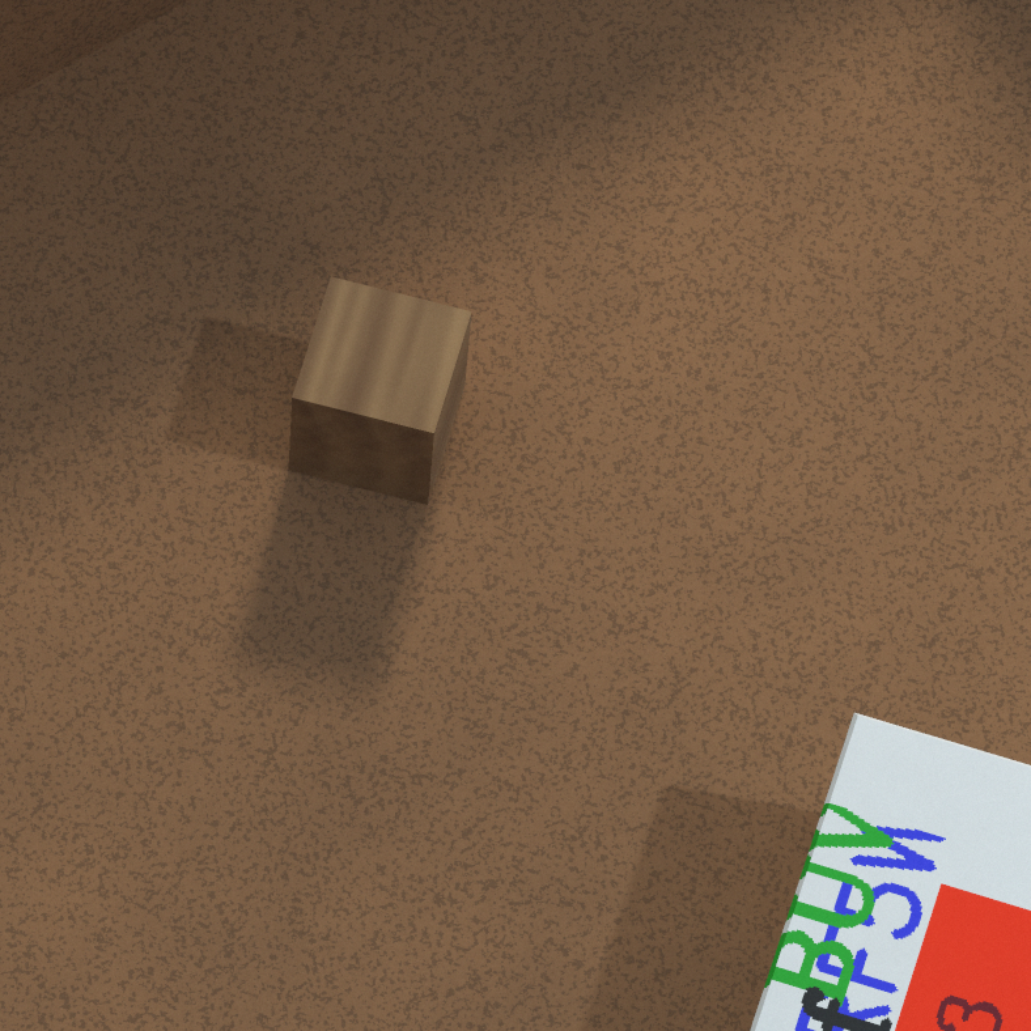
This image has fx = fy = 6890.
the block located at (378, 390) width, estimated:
1.1 inches.
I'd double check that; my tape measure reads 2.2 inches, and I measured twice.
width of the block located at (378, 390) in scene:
2.2 inches.
